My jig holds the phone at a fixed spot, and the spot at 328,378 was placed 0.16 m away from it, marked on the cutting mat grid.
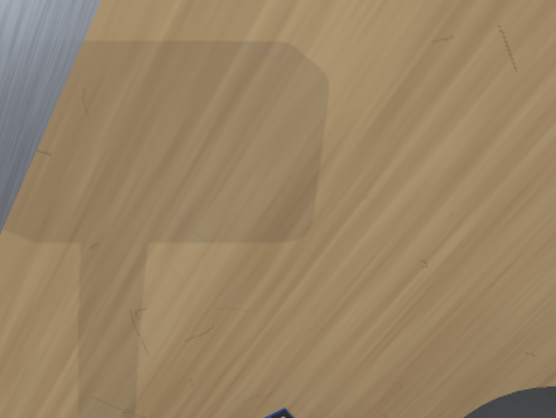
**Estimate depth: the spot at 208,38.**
0.12 m

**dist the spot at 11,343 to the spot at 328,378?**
0.107 m

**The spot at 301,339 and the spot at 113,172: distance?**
0.078 m

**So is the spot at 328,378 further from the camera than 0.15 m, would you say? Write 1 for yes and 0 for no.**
1

